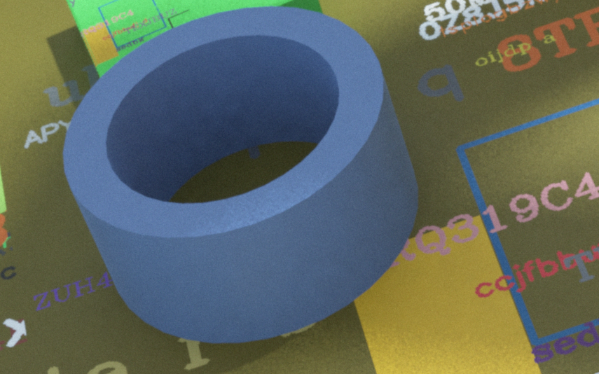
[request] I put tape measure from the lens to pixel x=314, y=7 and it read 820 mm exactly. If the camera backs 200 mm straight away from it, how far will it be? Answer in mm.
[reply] 1020 mm
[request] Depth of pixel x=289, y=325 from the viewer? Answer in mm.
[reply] 736 mm
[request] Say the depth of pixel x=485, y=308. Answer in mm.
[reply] 724 mm
